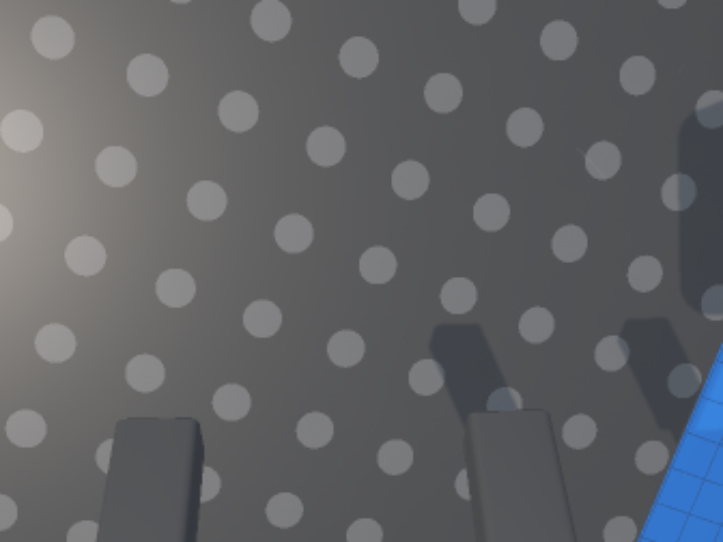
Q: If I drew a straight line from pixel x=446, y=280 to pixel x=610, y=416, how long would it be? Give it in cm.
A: It comes to 7.1 cm.
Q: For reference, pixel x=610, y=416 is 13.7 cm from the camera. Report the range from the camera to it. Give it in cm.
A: 13.7 cm.
